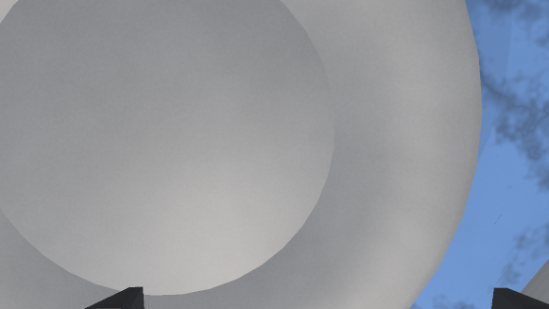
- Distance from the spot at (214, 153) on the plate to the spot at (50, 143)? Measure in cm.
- about 5.2 centimeters
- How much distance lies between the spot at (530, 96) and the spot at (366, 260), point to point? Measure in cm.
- about 7.9 centimeters
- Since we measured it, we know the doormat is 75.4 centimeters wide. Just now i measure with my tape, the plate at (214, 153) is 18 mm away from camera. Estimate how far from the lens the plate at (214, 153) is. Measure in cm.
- It looks closer to 18.4 centimeters, so I'd double-check that 18 mm.
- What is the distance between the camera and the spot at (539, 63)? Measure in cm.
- about 18.9 centimeters
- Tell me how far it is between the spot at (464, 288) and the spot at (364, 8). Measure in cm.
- about 11.2 centimeters
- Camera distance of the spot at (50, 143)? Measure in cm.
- about 17.8 centimeters
